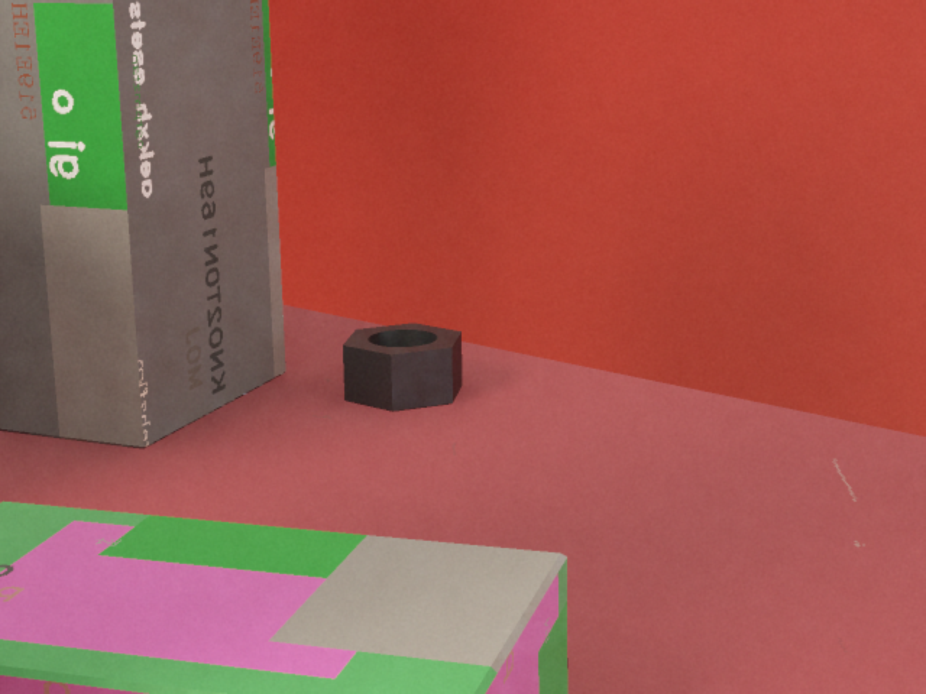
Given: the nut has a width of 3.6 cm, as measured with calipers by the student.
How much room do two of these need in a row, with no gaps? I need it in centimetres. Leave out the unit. 7.2
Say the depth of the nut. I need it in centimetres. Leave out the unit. 49.8
